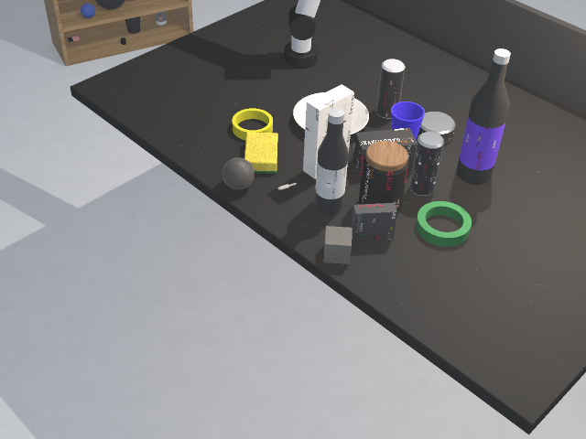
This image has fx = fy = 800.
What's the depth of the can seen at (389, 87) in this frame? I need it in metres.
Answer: Estimated at 1.82 m.
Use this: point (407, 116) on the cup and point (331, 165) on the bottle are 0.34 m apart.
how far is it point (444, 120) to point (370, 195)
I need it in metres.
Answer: 0.35 m
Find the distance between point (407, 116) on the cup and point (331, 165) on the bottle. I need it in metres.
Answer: Straight line: 0.34 m.
